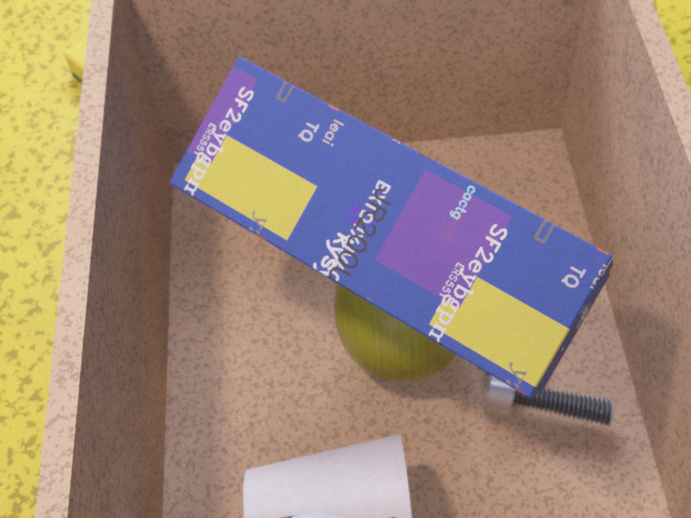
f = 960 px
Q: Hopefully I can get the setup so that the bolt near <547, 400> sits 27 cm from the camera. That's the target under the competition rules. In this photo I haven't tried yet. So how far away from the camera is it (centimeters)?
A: 54
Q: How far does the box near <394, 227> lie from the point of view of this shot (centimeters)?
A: 44
